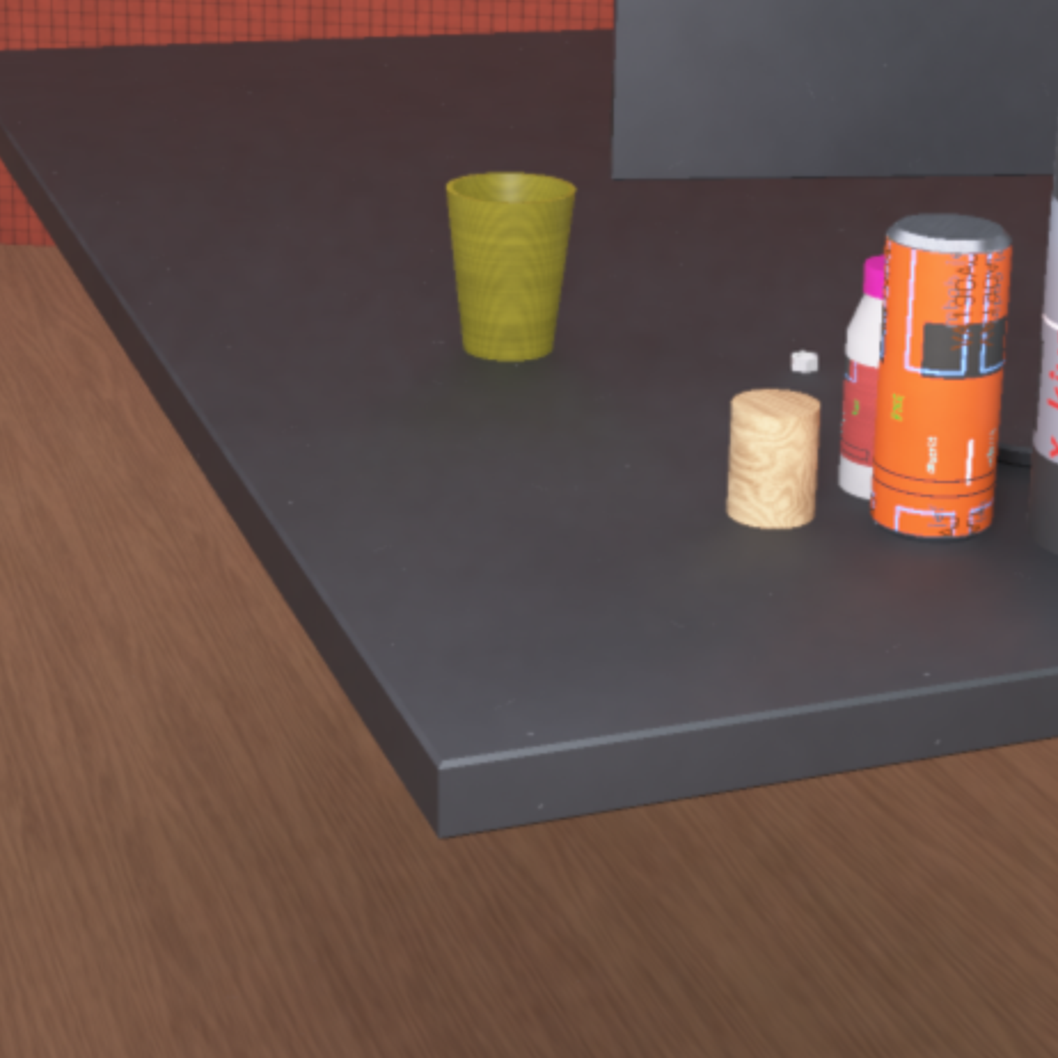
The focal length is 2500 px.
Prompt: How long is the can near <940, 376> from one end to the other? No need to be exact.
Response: 6 inches

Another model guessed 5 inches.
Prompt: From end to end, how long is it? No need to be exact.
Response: 6 inches

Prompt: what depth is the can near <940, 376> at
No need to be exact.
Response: 41 inches

